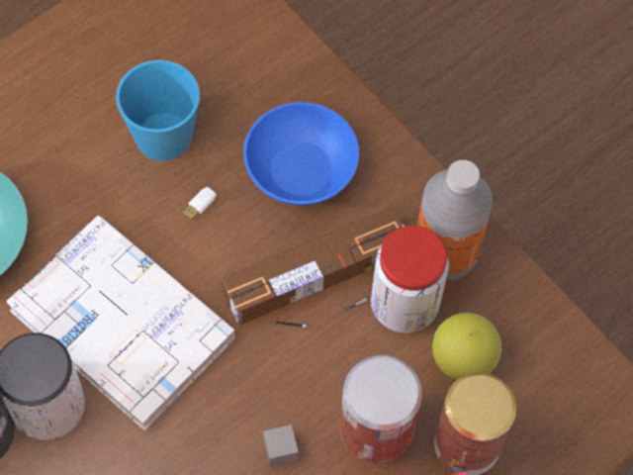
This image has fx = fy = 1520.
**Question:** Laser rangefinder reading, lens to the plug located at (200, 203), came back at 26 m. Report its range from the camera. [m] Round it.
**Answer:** Roughly 1.6 m. The 26 m figure must have the wrong number or unit.

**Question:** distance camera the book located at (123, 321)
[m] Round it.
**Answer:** approx. 1.5 m

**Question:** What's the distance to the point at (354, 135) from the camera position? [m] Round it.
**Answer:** approx. 1.6 m

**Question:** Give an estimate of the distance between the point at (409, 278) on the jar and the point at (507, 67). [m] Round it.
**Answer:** approx. 1.2 m

